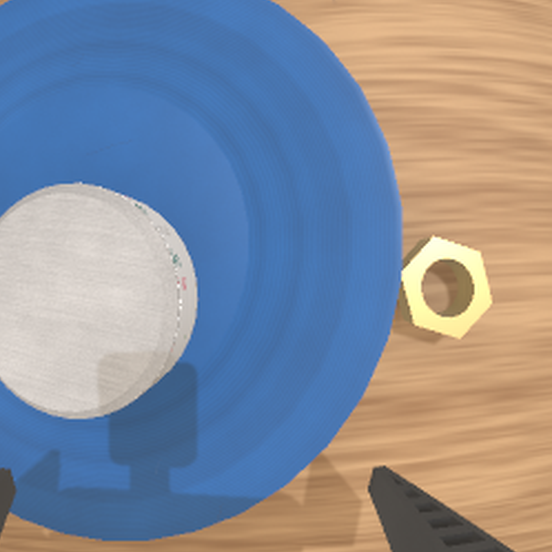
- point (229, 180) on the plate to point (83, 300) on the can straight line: 71 mm
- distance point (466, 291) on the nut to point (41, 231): 153 mm
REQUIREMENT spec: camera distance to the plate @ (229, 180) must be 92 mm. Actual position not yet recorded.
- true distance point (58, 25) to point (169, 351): 152 mm
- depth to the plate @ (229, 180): 166 mm
